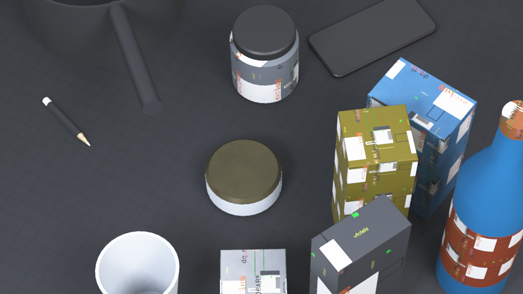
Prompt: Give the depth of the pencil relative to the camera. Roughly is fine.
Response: Somewhere near 133 cm.

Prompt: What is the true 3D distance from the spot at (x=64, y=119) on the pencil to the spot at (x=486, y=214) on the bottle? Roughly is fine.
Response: Approximately 53 cm.

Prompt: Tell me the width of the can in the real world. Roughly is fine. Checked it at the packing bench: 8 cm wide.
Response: 8 cm wide.

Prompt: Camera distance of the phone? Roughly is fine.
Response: That's 132 cm.

